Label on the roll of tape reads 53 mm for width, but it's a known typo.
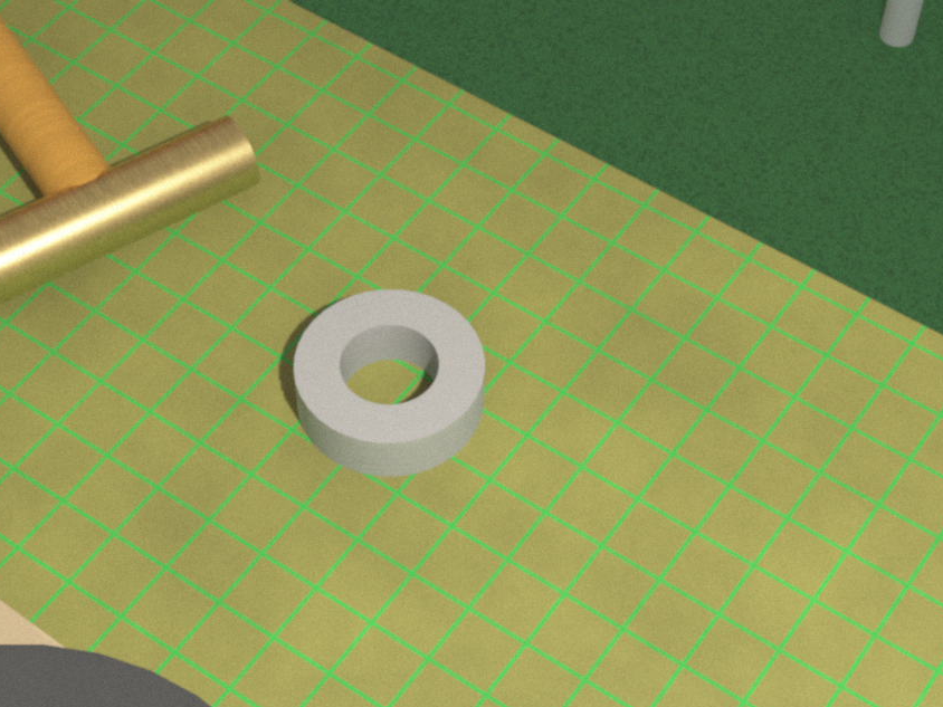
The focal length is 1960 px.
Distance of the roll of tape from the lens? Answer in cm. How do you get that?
Actual size ~ 6.0 cm
Endpoints: (295, 383), (484, 383)
Size in pixels = 484 - 295 = 189 px
Depth = focal length * actual size / size in pixels = 1960 * 6.0 / 189 = 62.2 cm
